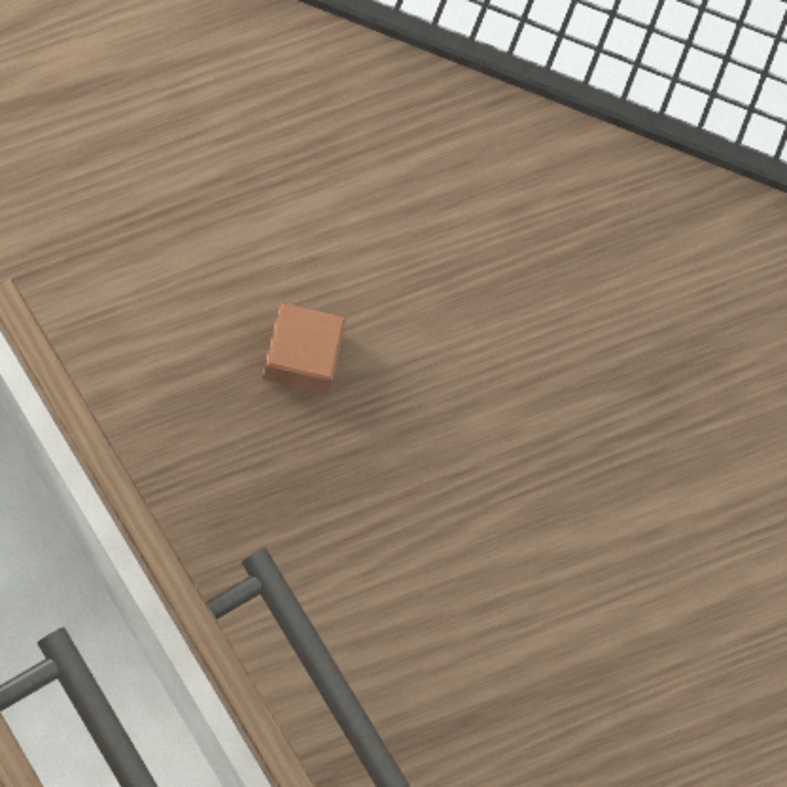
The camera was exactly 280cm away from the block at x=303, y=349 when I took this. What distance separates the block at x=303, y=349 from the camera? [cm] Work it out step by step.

Depth ≈ 280.0 cm (from the question)
So the depth is 280.0 cm.
